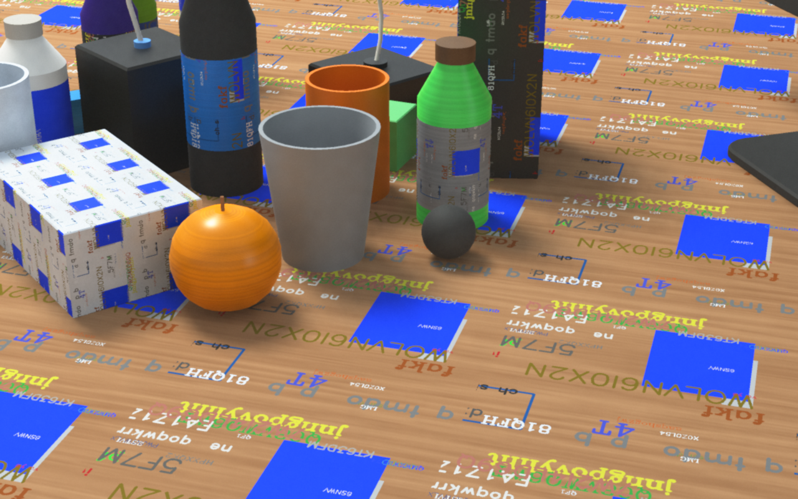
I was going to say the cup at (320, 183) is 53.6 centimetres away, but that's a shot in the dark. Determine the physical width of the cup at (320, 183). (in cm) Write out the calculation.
Distance: about 96.7 cm
Edge pixels: (271, 197), (374, 178)
Size in pixels = sqrt((374 - 271)^2 + (197 - 178)^2) = 105 px
Focal length: about 1370 px
Physical size = distance * size in pixels / focal length = 96.7 * 105 / 1370 = 7.4 cm
